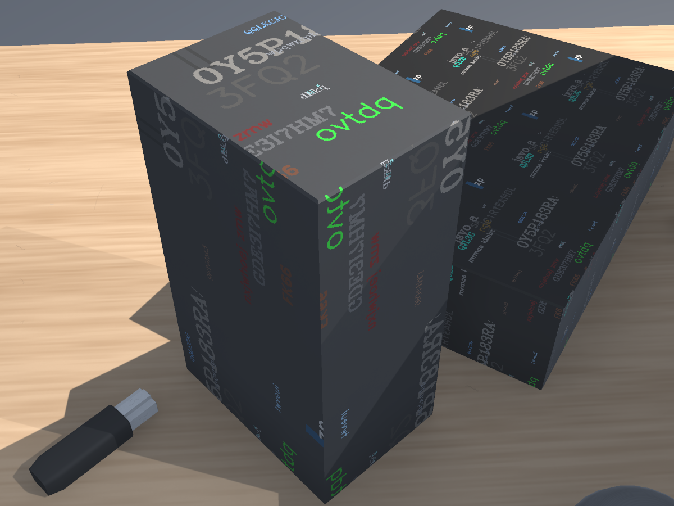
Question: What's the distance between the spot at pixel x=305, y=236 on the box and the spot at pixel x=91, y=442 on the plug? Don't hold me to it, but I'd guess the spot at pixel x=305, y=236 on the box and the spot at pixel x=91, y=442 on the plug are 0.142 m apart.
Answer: approximately 0.163 m

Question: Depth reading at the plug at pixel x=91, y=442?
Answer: approximately 0.339 m

